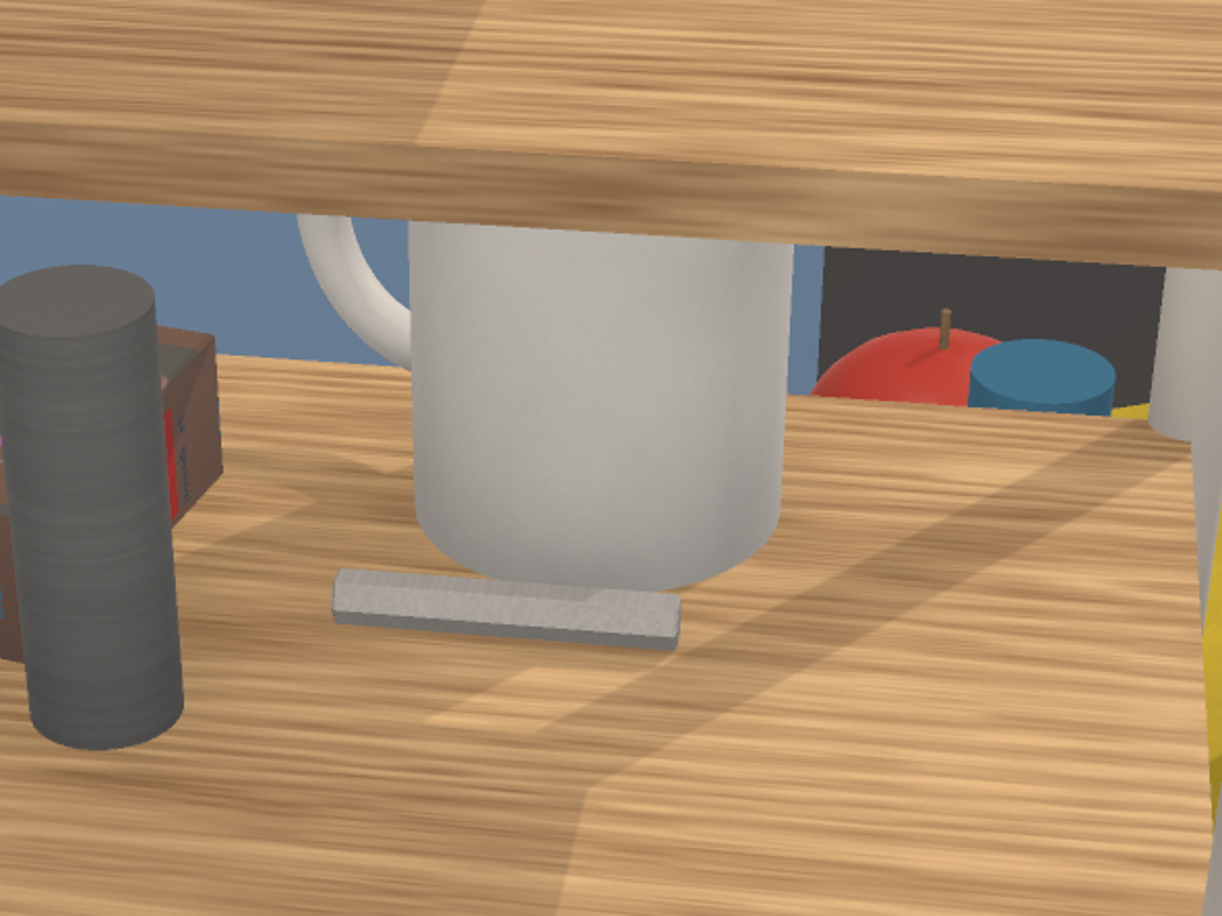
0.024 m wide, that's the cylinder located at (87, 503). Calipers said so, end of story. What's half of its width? 0.012 m
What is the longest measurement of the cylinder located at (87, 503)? 0.076 m
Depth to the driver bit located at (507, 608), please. 0.492 m
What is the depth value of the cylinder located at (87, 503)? 0.446 m
